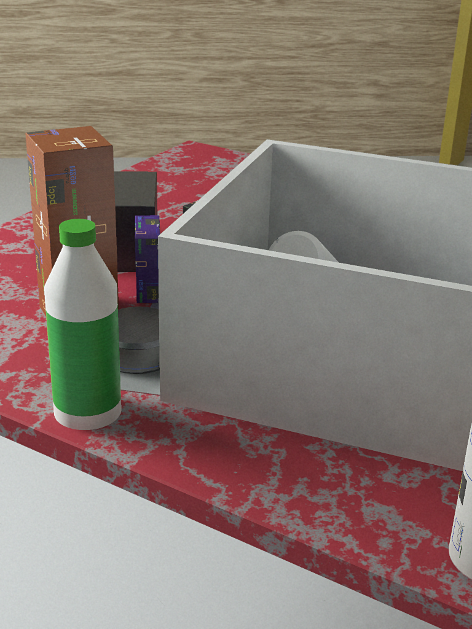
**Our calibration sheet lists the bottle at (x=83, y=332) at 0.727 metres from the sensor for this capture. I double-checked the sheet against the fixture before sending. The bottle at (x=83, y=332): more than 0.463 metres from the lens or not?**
Yes

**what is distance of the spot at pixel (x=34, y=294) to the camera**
Around 0.986 metres

